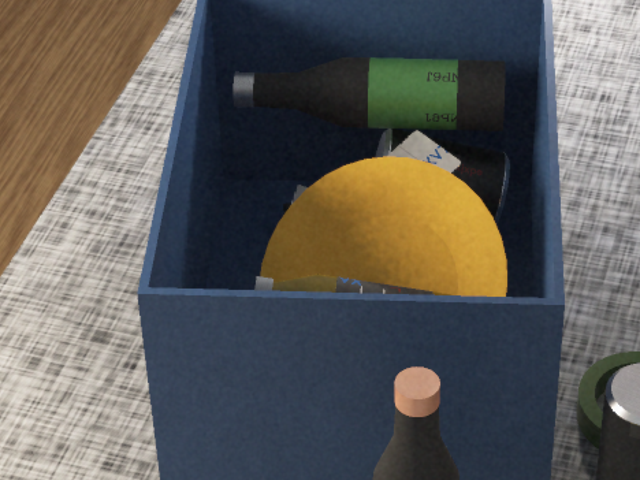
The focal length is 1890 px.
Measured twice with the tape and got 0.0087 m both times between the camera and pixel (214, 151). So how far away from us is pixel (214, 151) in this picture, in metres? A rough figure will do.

About 1.7 m, going by the photo. Is 0.0087 m a typo?

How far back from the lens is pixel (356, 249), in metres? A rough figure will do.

roughly 1.5 m

